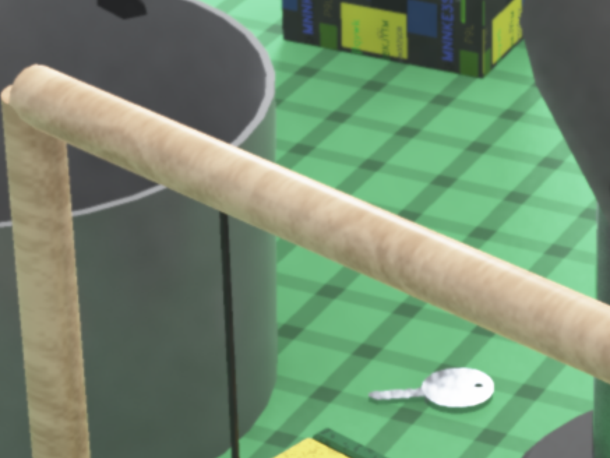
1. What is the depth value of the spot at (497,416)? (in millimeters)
1061
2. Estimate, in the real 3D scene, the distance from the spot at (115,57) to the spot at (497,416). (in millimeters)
204
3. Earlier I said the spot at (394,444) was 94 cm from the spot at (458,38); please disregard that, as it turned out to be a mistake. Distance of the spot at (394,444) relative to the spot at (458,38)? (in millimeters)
293
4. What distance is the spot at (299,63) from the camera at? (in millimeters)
1316
